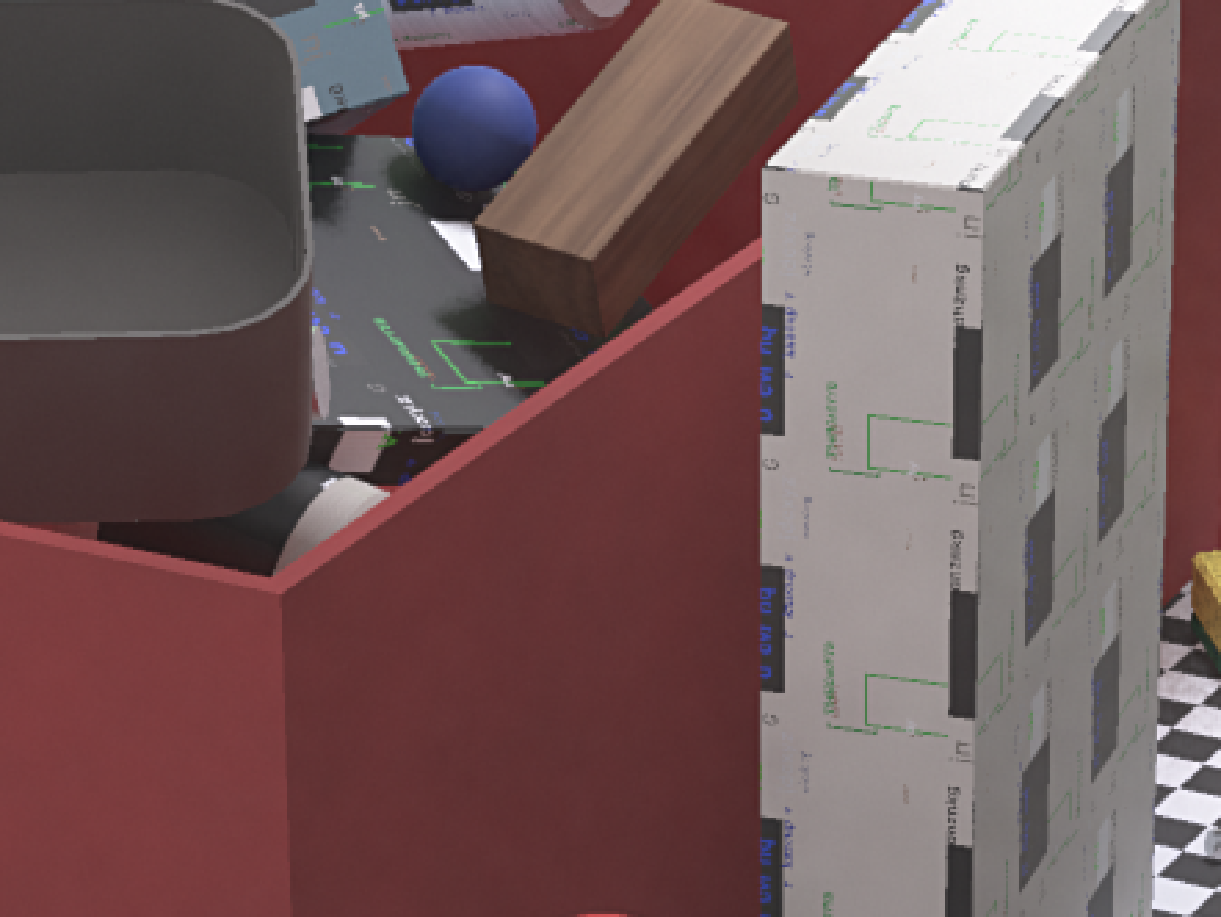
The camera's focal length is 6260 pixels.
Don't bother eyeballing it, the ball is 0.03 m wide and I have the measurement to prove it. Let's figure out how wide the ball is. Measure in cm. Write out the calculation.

True size ≈ 3.0 cm (from the question)
So the width is 3.0 cm.
